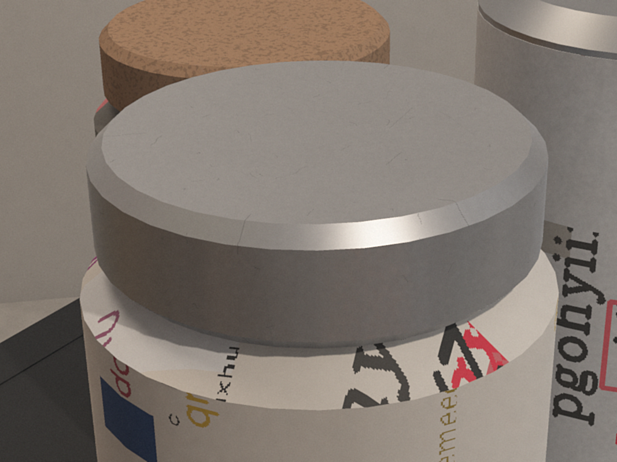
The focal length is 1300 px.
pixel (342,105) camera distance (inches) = 6.5
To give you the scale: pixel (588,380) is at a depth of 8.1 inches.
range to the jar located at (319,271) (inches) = 5.3
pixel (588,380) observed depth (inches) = 8.1
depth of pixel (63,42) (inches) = 97.3
